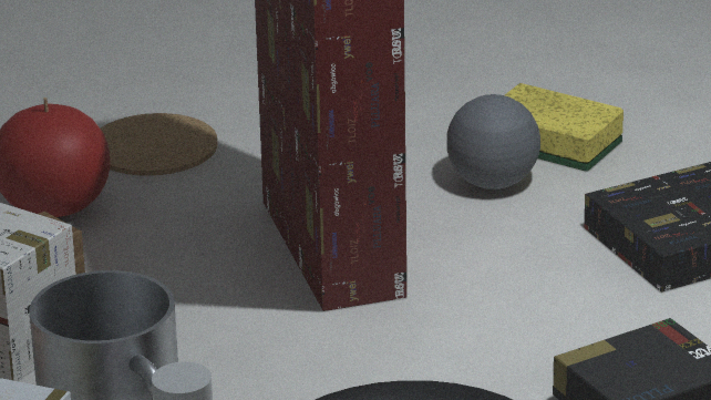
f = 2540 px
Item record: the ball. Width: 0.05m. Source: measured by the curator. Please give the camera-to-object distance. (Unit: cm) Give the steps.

True size ≈ 5.0 cm (given)
Endpoints: (460, 174), (526, 108)
Apparent size = √((526 − 460)² + (174 − 108)²) = 93 px
Distance from the camera = focal length × true size ÷ apparent size = 2540 × 5.0 ÷ 93 = 136.6 cm
